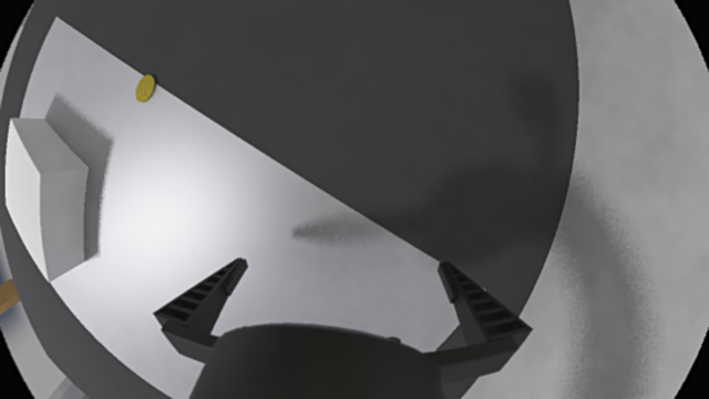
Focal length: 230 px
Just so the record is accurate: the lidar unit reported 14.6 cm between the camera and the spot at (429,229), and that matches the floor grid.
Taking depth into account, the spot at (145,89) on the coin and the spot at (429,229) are 22 cm apart.
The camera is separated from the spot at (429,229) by 14.6 cm.
